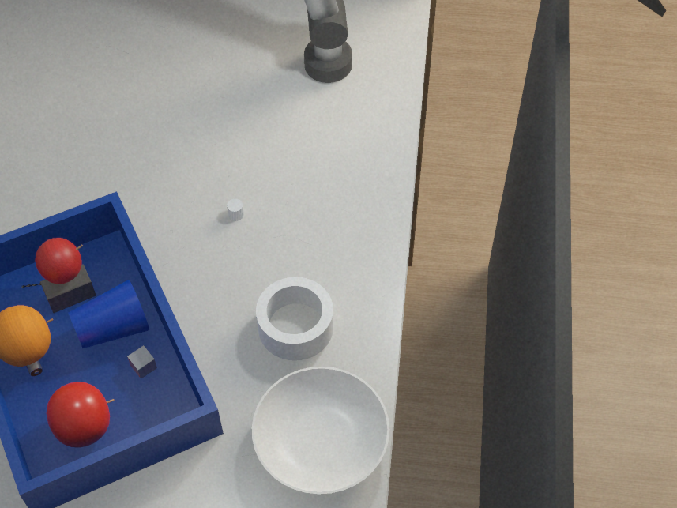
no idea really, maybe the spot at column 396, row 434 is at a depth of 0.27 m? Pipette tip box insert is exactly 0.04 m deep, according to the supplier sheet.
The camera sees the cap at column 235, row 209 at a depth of 1.64 m.
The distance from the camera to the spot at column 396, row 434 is 2.43 m.
